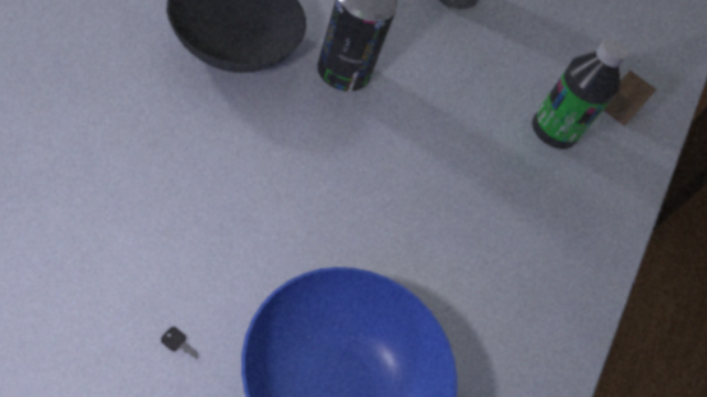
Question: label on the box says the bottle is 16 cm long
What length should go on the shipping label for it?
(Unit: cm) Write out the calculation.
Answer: True span = 16.0 cm (from the question)
There's nothing to calculate: the length is 16.0 cm.
